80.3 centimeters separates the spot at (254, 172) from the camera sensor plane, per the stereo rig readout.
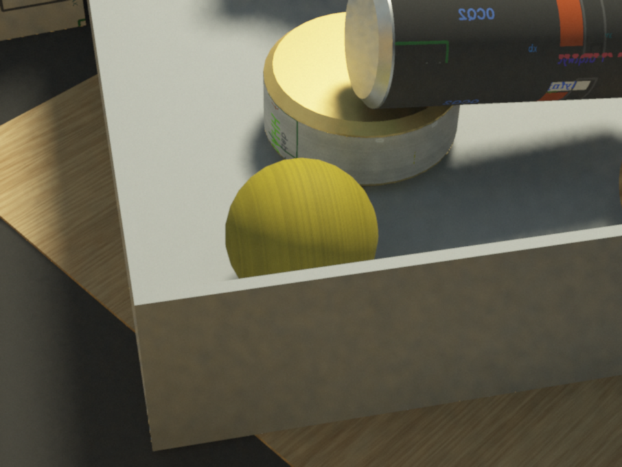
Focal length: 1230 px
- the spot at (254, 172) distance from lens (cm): 80.3
